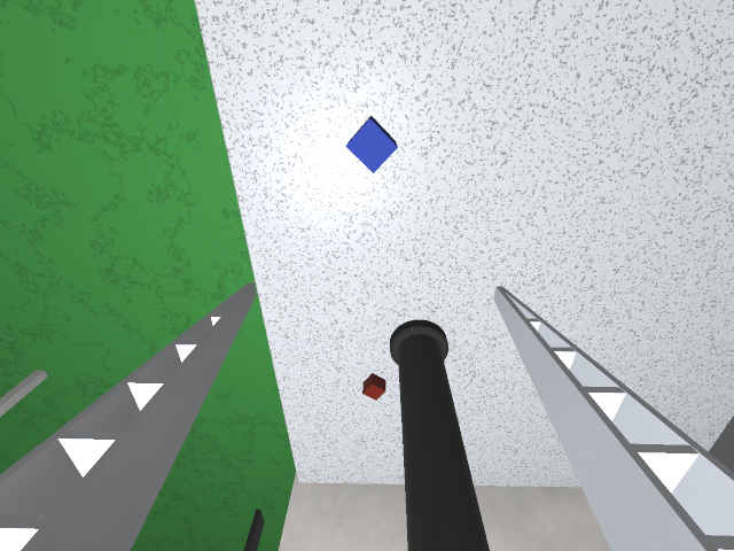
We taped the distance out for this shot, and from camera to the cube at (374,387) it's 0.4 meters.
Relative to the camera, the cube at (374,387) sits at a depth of 0.4 meters.
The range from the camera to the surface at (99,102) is 0.83 meters.
